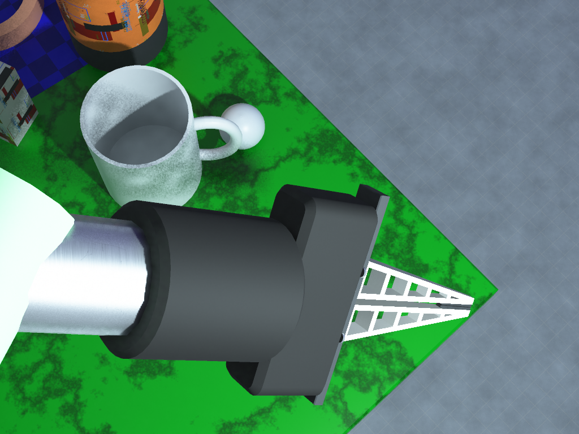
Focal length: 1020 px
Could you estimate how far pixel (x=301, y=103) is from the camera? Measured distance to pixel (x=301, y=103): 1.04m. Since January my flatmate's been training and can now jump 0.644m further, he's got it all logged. 1.04m
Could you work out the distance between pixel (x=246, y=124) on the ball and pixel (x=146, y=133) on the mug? 0.109m
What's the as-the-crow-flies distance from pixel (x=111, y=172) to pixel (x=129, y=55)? 0.167m
